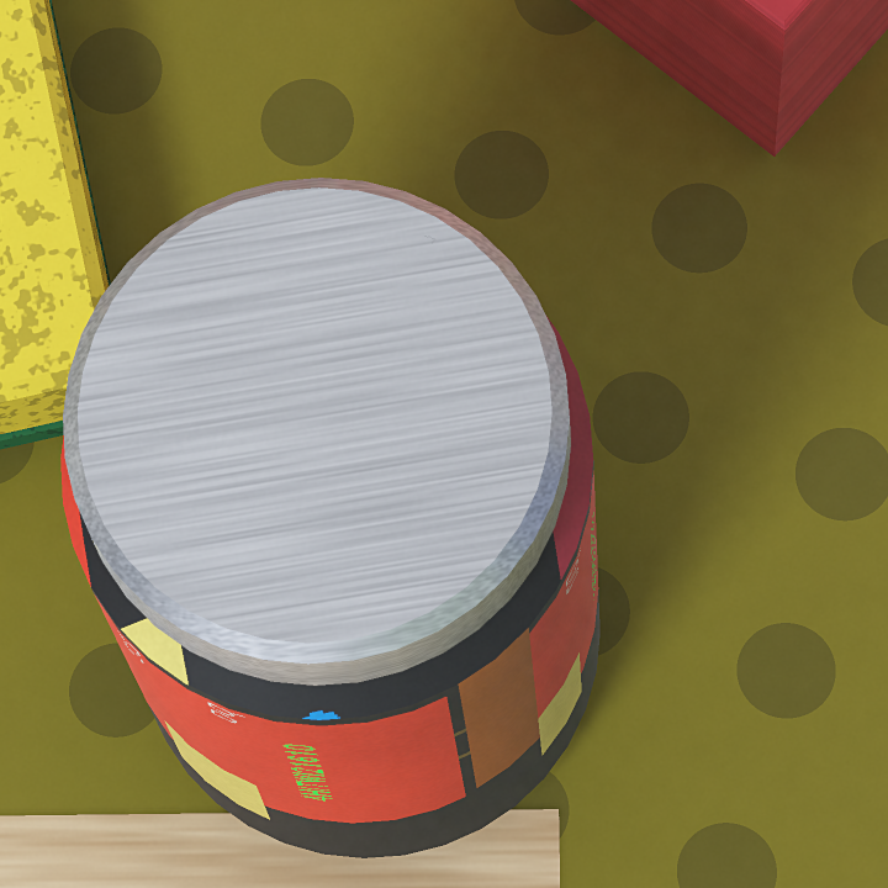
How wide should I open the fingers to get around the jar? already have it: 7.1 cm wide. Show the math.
Actual size = 7.1 cm (from the question)
So the width is 7.1 cm.
